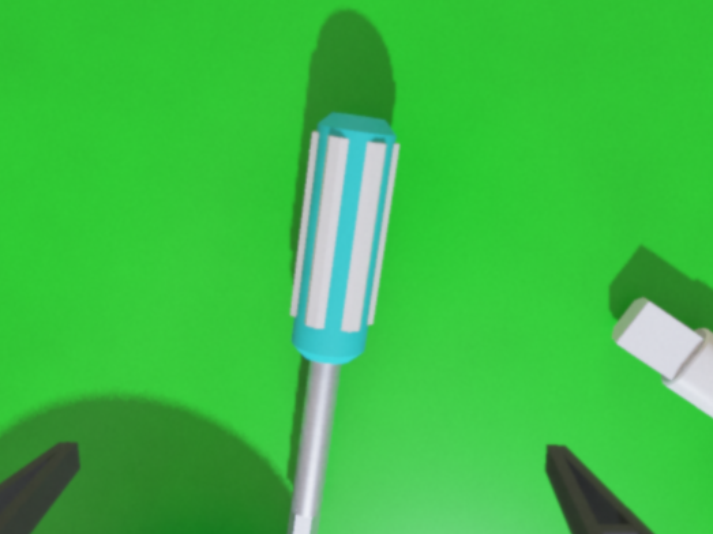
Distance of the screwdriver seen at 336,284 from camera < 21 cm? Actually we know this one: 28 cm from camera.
No.

